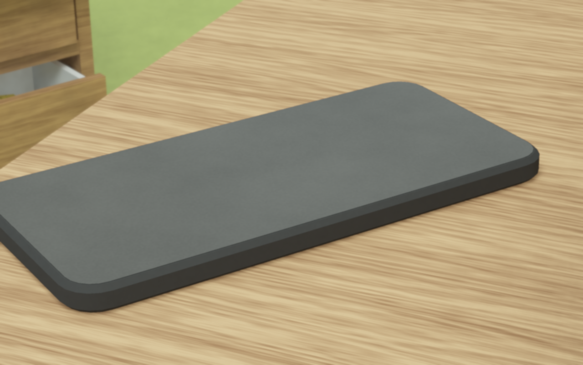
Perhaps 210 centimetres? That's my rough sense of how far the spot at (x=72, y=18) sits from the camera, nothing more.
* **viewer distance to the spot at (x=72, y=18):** 181.7 centimetres
